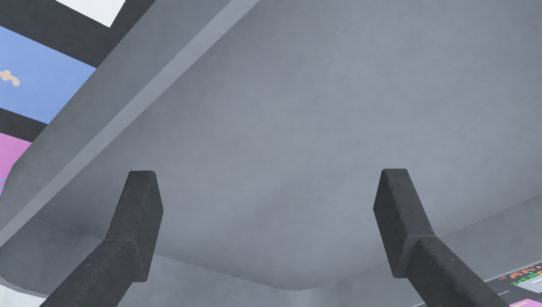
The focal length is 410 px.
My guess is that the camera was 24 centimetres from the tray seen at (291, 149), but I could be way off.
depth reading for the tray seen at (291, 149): 18 centimetres
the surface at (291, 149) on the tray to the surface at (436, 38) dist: 7 centimetres
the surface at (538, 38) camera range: 15 centimetres
